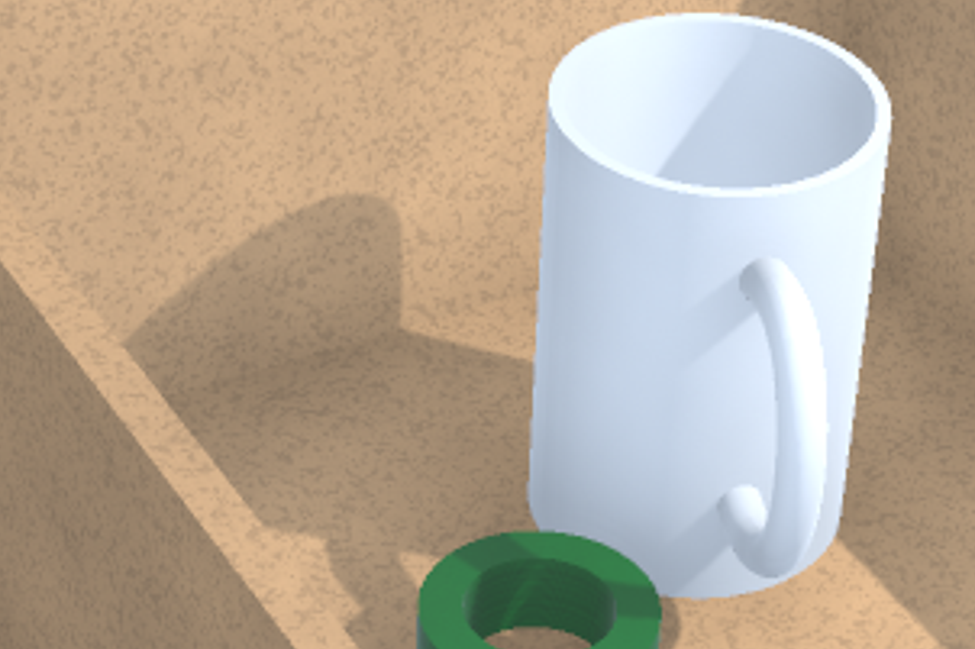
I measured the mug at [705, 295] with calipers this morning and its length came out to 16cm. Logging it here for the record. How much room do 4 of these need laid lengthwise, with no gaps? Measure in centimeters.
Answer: 64cm
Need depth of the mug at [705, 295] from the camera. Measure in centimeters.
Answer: 89.7cm
